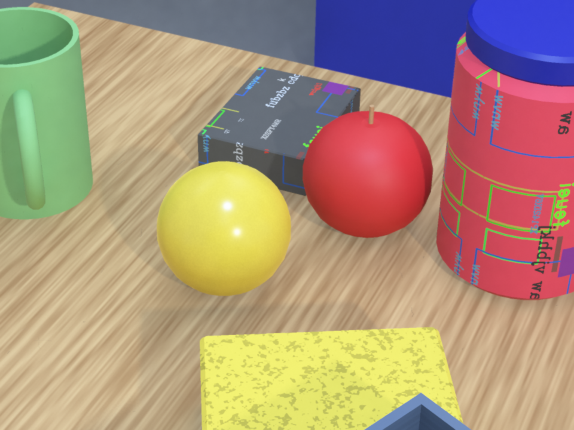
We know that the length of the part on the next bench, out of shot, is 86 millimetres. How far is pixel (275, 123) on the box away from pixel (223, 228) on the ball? ~145 millimetres
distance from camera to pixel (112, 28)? ~851 millimetres
